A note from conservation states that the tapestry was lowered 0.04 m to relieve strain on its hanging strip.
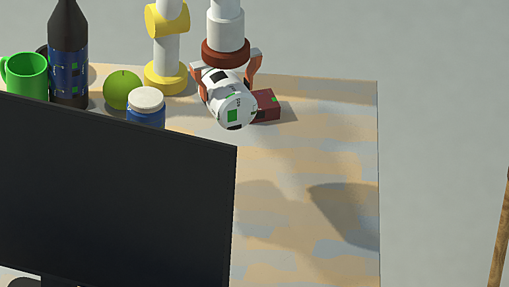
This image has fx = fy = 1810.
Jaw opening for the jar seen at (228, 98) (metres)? 0.07
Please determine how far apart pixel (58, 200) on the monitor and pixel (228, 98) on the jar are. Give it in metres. 0.43
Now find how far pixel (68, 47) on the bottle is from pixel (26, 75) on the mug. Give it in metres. 0.16
